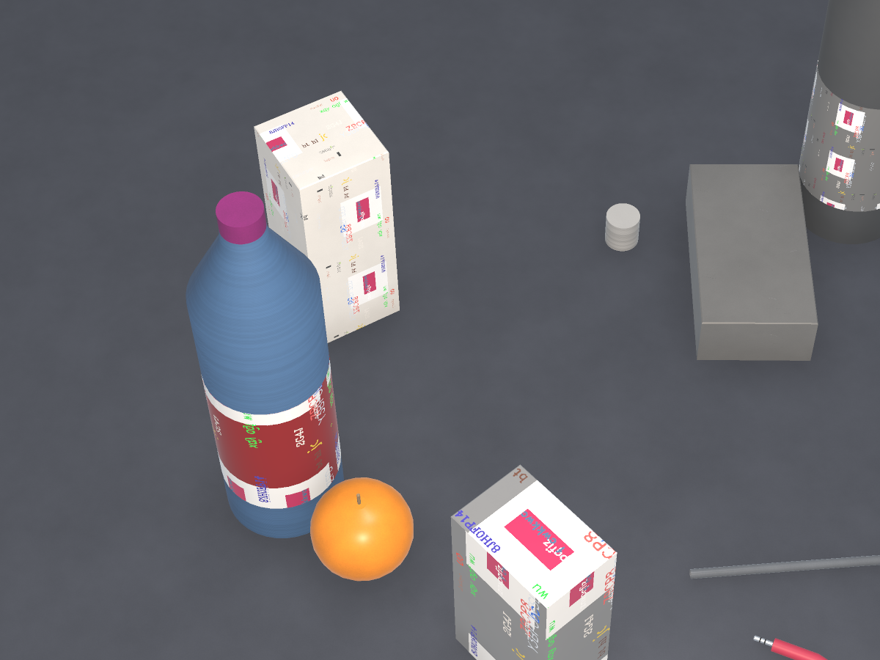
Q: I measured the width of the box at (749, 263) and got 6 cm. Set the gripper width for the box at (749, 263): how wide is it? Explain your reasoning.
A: Actual size = 6.0 cm (as stated)
No estimate is needed, so the answer is 6.0 cm.
